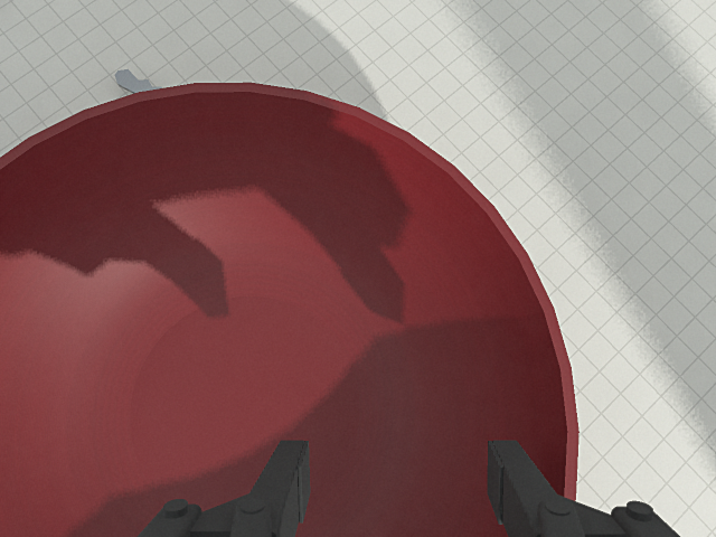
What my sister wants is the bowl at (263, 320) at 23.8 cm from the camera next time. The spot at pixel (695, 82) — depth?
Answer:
22.4 cm
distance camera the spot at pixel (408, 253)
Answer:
17.8 cm
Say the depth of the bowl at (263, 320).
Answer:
19.1 cm
